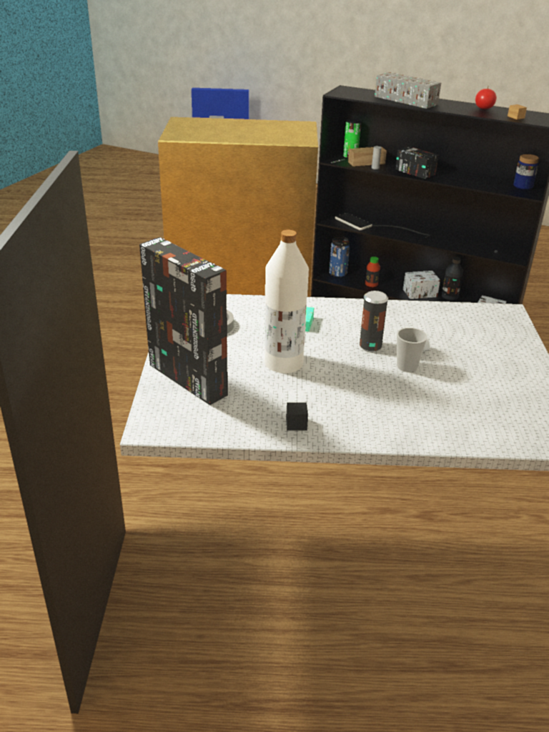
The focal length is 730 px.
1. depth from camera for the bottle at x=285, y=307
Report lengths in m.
1.52 metres
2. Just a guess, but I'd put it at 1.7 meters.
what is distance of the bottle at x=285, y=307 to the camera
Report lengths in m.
1.52 metres
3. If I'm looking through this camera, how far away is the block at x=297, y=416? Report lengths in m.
1.42 metres
